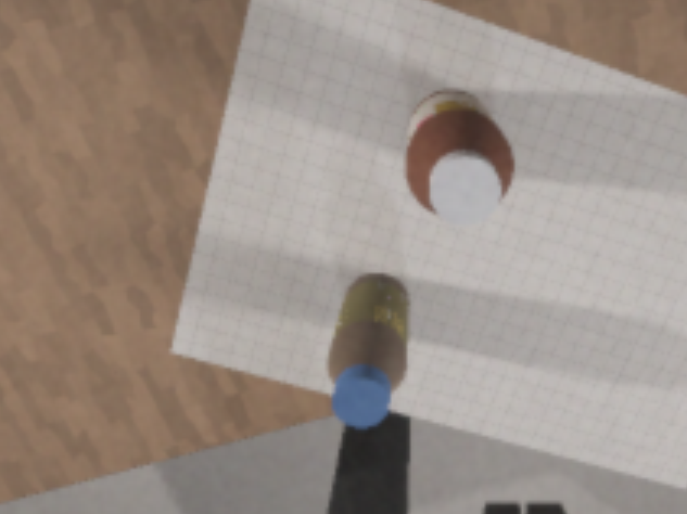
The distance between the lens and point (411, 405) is 46.5 cm.
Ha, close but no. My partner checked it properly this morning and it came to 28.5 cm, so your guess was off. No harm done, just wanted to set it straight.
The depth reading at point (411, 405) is 28.5 cm.
